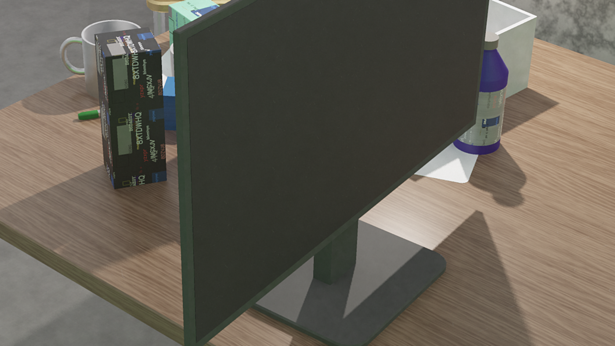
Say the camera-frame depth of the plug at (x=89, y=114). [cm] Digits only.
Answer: 184
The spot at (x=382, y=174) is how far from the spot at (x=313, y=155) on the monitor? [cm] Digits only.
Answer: 18
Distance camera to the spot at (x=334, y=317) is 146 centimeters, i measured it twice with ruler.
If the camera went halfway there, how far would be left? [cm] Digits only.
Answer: 73
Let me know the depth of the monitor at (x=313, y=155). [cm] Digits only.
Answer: 135
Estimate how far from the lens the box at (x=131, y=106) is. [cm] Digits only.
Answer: 163
